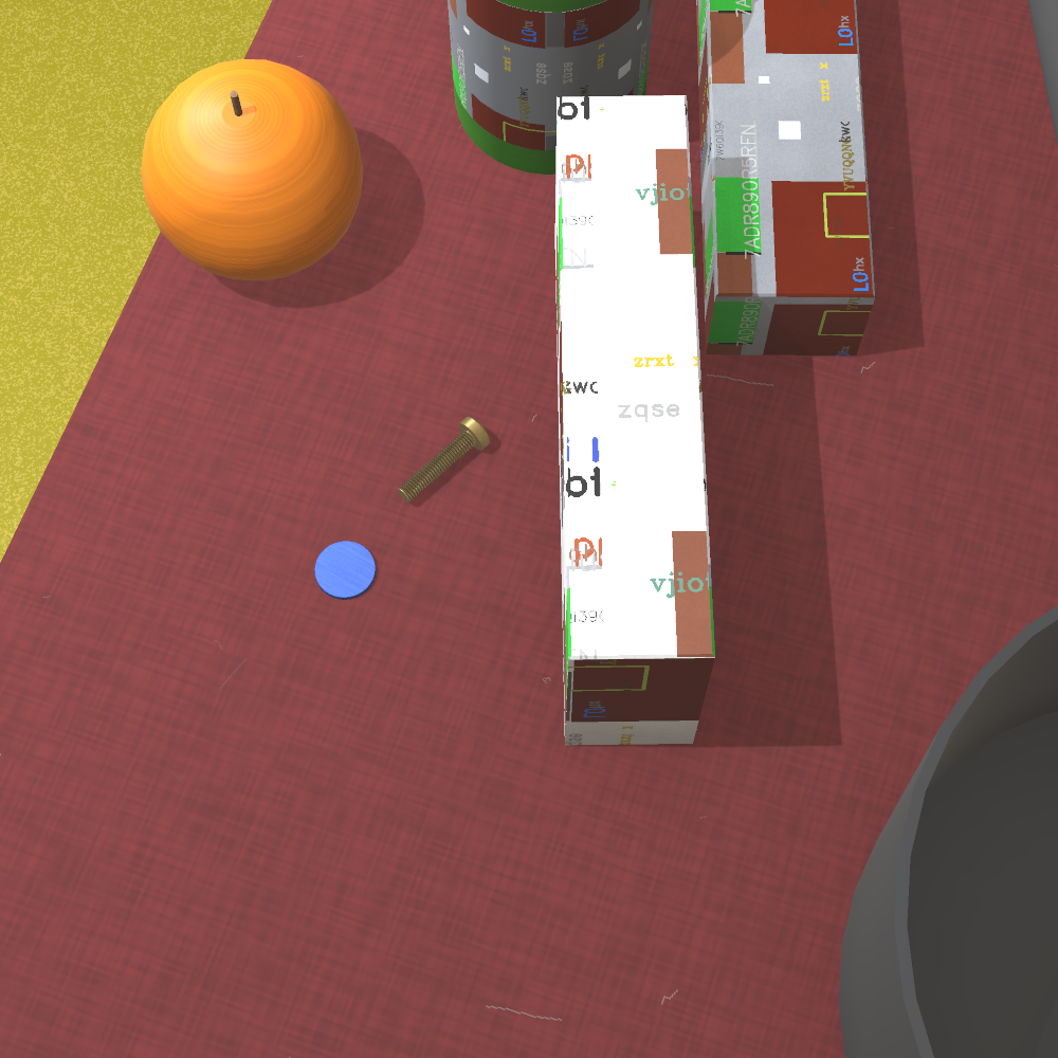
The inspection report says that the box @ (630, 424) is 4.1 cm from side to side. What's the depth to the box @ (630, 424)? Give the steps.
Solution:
Real size ≈ 4.1 cm (given)
Opposite edges: (559, 421), (703, 418)
Size in the image = √((703 − 559)² + (421 − 418)²) = 144 px
Focal length ≈ 1940 px
Distance = focal length × real size / size in the image = 1940 × 4.1 / 144 = 55.2 cm
